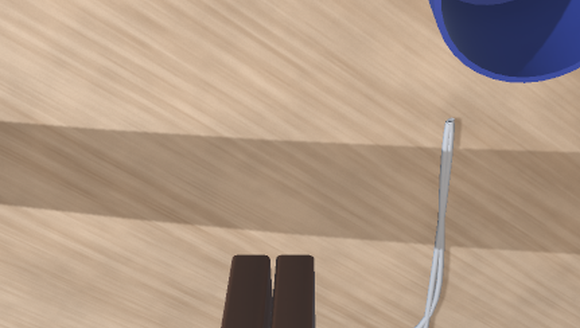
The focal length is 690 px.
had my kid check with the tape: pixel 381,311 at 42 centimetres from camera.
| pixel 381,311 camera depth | 42 centimetres. |
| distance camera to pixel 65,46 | 31.8 centimetres. |
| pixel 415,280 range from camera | 40.4 centimetres. |
